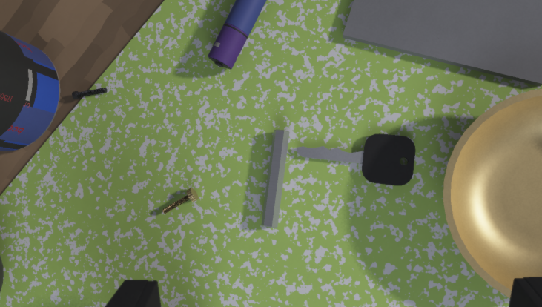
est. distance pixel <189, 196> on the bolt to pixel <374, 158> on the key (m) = 0.096
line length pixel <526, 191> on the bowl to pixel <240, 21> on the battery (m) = 0.159
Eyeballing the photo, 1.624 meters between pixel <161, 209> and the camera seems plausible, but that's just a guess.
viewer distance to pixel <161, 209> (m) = 0.238
